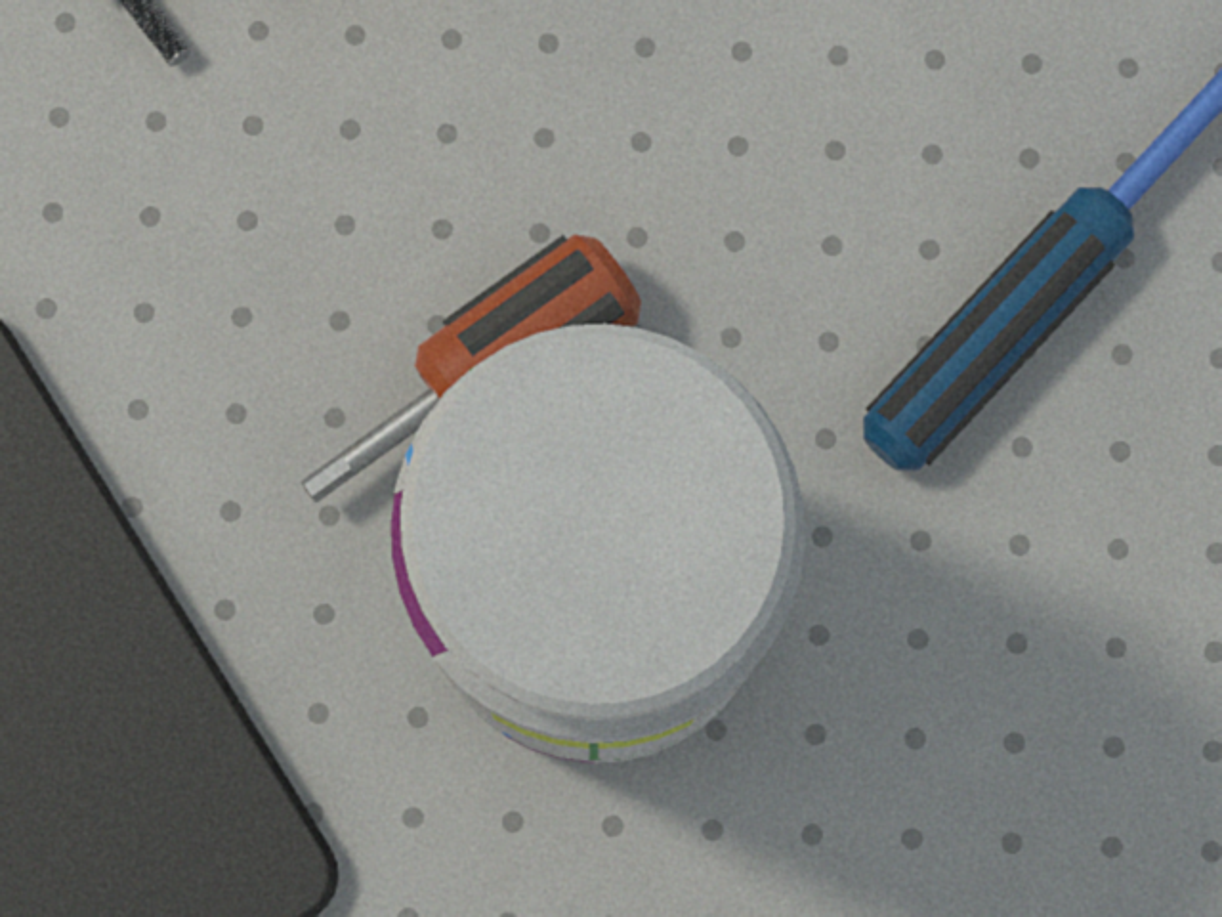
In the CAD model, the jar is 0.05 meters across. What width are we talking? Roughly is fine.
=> For the jar, the width is 0.05 meters.
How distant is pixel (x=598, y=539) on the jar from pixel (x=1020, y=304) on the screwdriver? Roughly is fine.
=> The distance from pixel (x=1020, y=304) on the screwdriver to pixel (x=598, y=539) on the jar is 0.12 meters.
